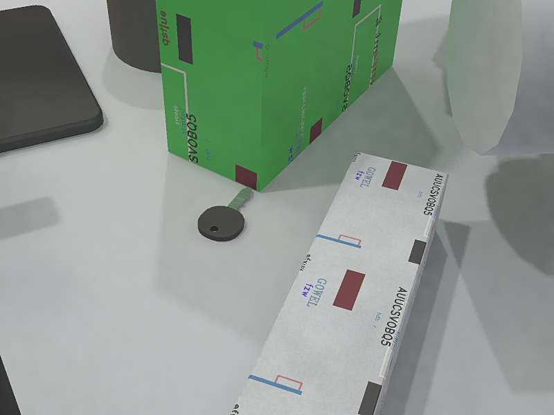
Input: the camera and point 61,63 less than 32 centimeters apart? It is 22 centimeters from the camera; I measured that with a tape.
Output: yes
